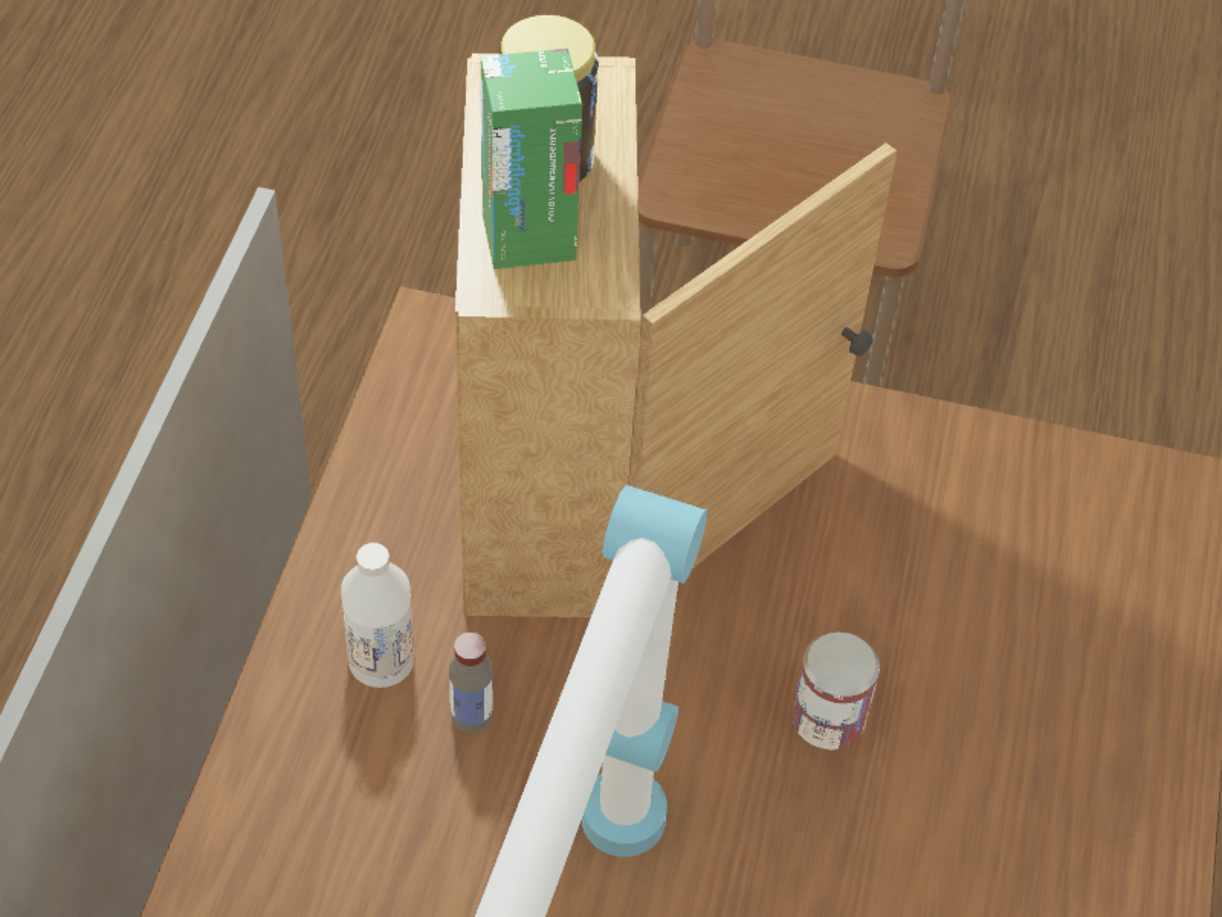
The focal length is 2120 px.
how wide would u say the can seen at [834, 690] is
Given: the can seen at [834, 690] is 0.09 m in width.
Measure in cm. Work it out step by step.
Physical span = 9.0 cm (given)
No estimate is needed, so the answer is 9.0 cm.
